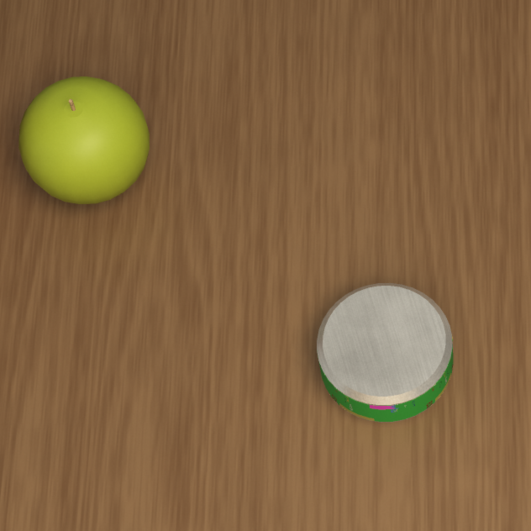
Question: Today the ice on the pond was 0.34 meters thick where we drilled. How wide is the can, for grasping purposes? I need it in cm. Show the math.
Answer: Distance from the camera ~ 128.9 cm
Edge pixels: (319, 364), (452, 340)
Size in the image = sqrt((452 - 319)**2 + (364 - 340)**2) = 135 px
Focal length ~ 2070 px
True size = distance from the camera * size in the image / focal length = 128.9 * 135 / 2070 = 8.4 cm
